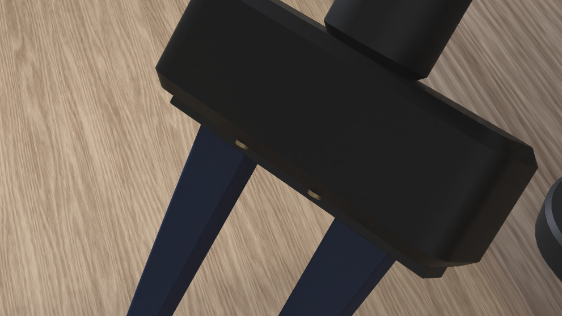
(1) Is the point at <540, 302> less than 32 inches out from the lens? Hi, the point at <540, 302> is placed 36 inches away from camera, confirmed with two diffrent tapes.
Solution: no
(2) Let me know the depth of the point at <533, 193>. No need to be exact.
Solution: 40 inches
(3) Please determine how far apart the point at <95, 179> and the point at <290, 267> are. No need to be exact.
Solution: 18 inches
